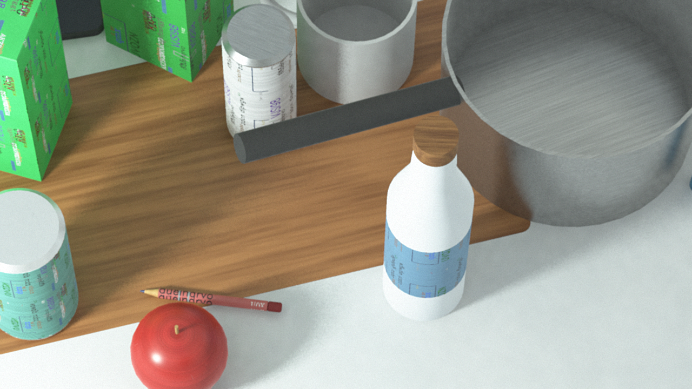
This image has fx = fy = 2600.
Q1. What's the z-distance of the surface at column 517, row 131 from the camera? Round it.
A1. about 198 cm

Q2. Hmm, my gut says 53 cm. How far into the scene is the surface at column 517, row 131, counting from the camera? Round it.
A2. about 198 cm

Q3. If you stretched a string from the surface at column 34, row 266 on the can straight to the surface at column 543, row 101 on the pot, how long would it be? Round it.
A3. about 43 cm

